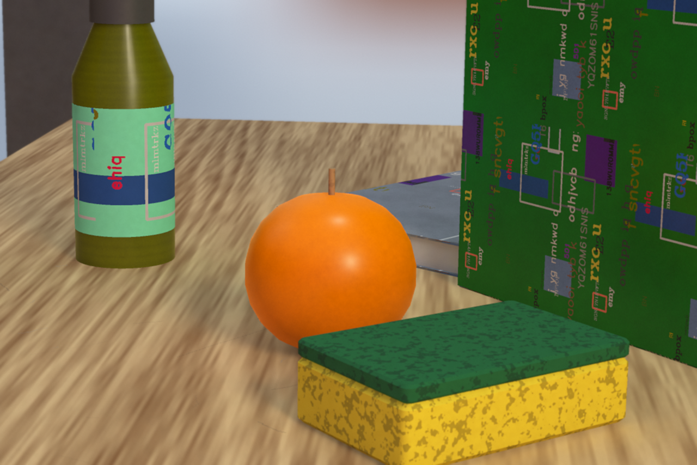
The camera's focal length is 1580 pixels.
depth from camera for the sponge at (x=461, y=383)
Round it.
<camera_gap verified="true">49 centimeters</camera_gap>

49 centimeters

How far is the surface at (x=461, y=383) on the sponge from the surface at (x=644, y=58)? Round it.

18 centimeters

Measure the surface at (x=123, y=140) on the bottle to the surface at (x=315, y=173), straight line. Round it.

27 centimeters

